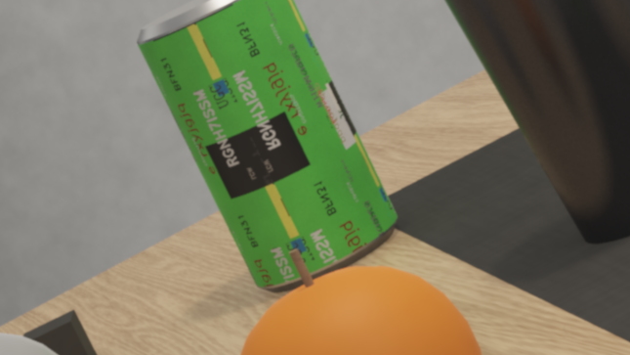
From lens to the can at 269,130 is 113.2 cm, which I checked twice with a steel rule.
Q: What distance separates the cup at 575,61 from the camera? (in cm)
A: Approximately 91.1 centimeters.
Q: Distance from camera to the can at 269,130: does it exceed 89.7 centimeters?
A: Yes.
